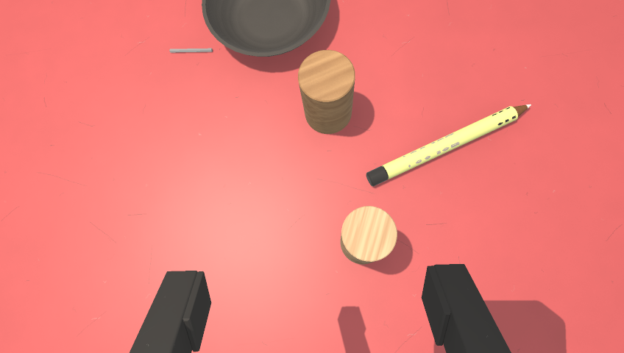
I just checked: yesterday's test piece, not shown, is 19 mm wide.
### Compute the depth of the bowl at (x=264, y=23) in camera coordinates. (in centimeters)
32.7

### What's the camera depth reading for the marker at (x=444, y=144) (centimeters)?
28.5

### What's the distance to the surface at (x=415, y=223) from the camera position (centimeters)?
28.4

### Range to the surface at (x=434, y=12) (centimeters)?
32.5

